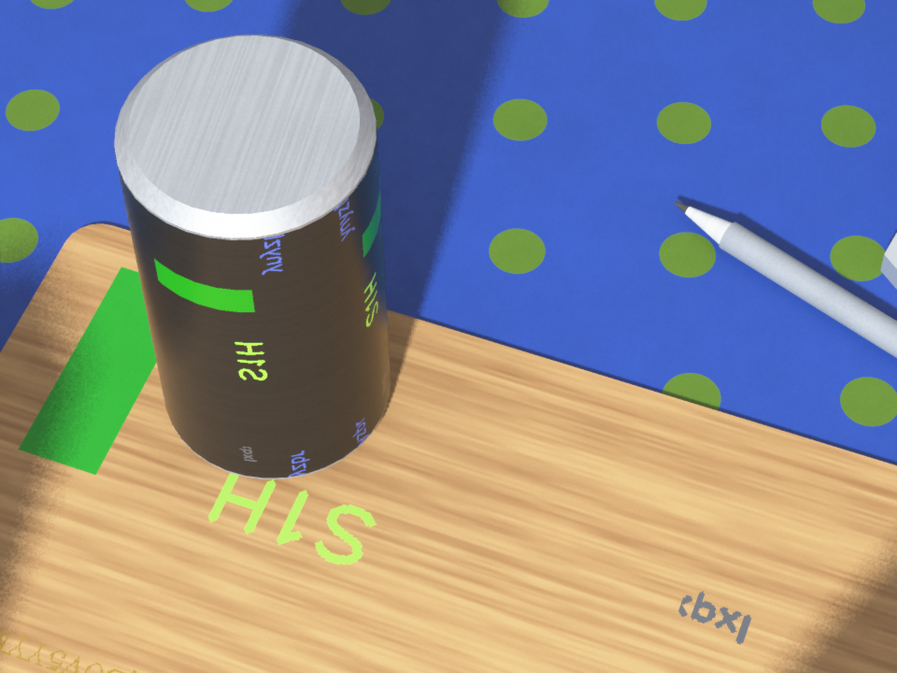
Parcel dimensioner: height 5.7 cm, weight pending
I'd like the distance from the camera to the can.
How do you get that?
Physical size ~ 6.5 cm
Edges: (140, 281), (382, 232)
Size in pixels = sqrt((382 - 140)**2 + (281 - 232)**2) = 247 px
Focal length ~ 2390 px
Depth = focal length * physical size / size in pixels = 2390 * 6.5 / 247 = 62.9 cm
